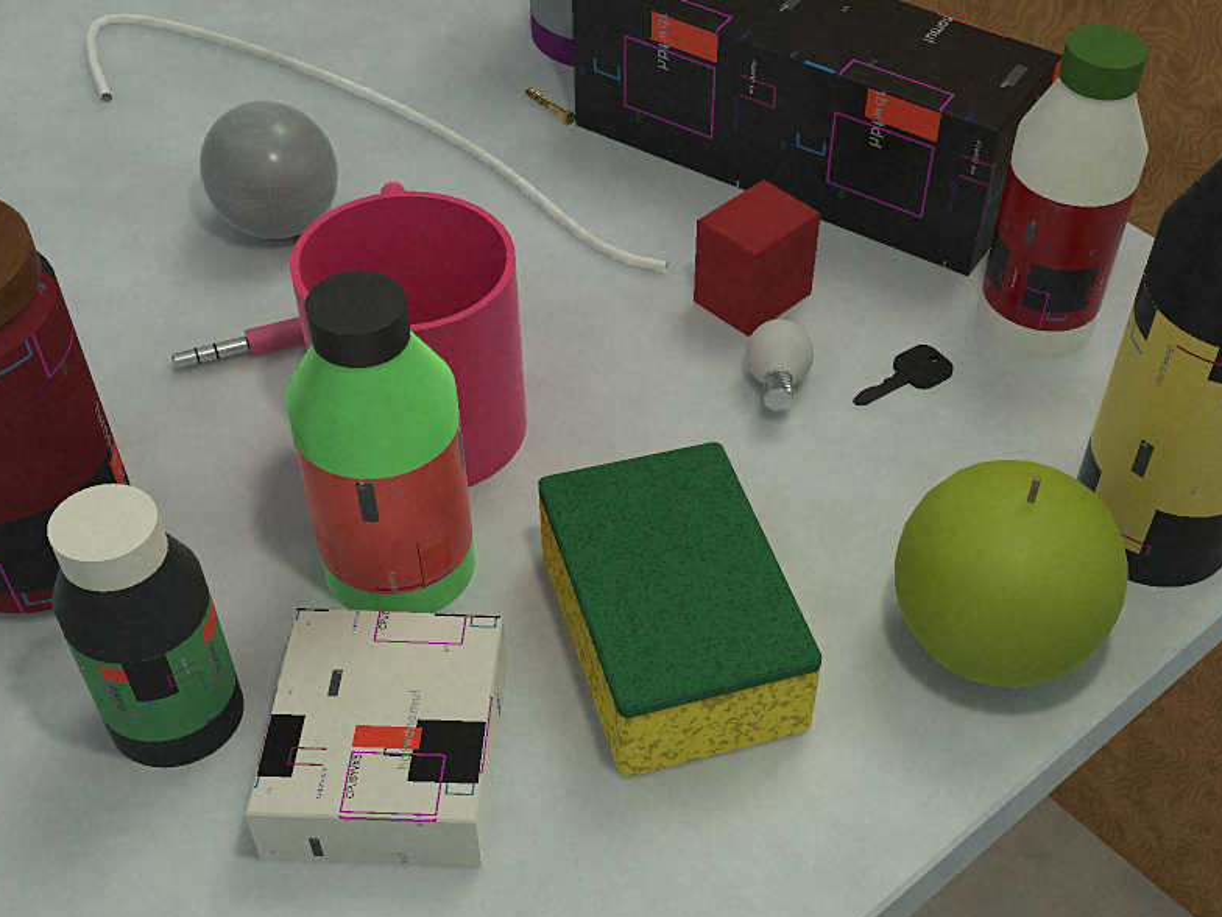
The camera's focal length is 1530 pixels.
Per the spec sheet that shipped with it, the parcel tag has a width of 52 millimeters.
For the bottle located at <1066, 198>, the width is 48 millimeters.
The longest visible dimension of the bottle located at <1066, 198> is 134 millimeters.
